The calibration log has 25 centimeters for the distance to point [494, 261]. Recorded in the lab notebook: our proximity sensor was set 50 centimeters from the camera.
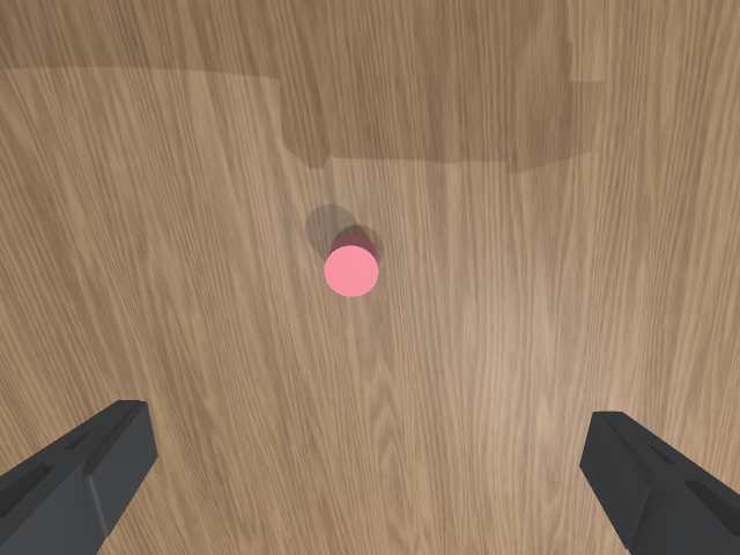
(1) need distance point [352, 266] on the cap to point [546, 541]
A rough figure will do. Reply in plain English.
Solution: Straight line: 26 centimeters.
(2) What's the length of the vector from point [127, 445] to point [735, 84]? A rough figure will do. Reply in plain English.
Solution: I get 29 centimeters.
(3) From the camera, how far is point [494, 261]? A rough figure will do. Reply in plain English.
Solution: The answer is 25 centimeters.
